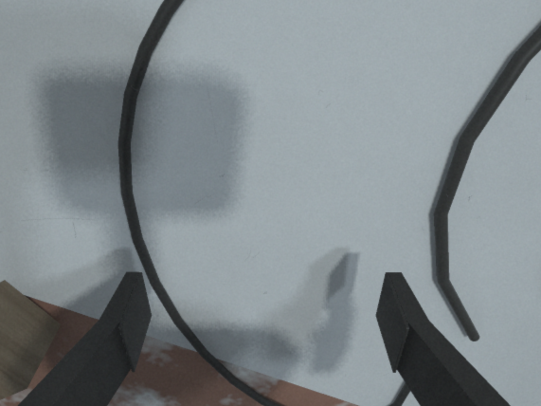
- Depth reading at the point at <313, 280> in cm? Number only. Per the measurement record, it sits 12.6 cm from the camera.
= 12.6
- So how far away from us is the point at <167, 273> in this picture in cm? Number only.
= 12.3
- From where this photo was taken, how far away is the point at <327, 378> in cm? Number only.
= 15.3
